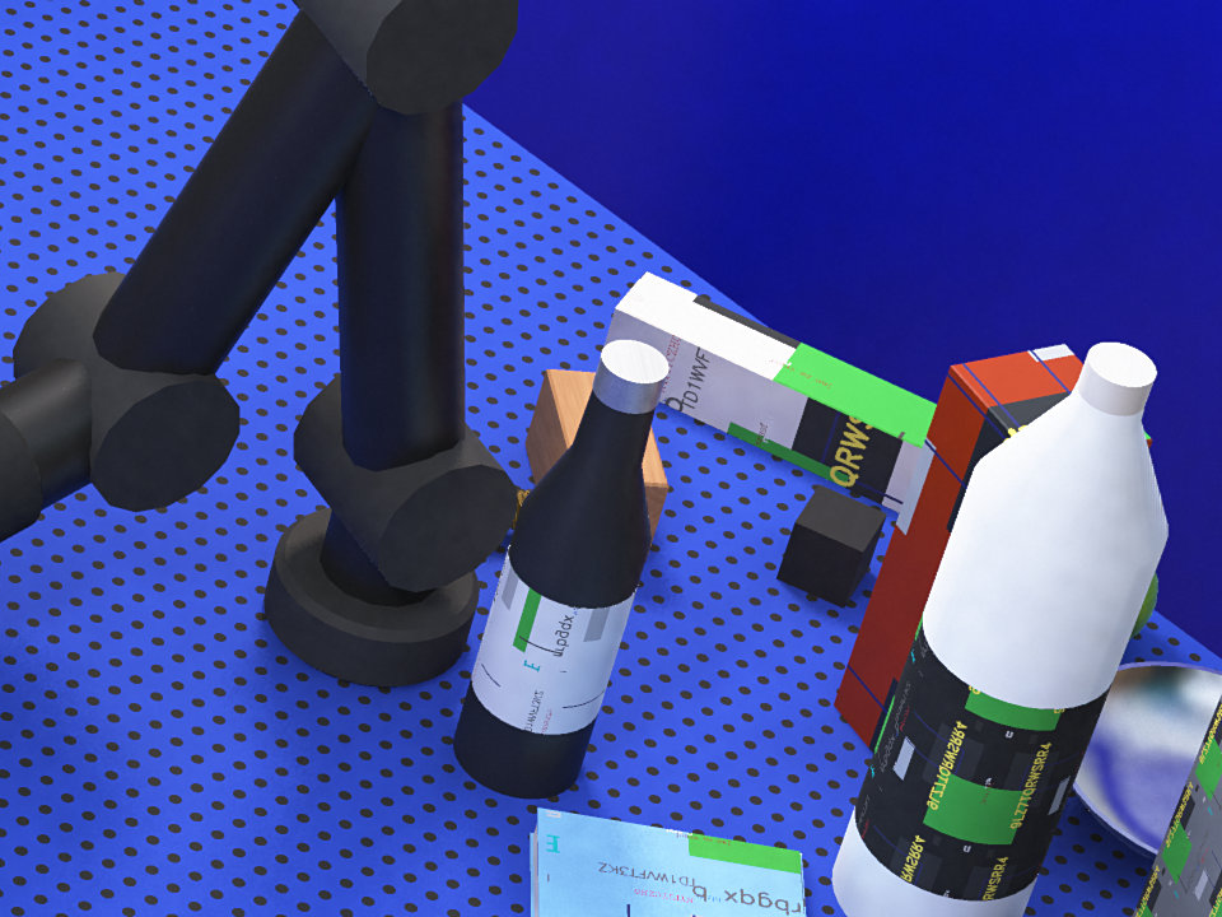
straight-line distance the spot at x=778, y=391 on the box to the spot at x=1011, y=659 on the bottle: 39 centimeters.
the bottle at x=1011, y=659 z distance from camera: 240 centimeters.
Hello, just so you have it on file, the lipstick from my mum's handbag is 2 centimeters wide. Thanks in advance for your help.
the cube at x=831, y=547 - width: 4 centimeters.
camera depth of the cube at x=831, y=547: 268 centimeters.
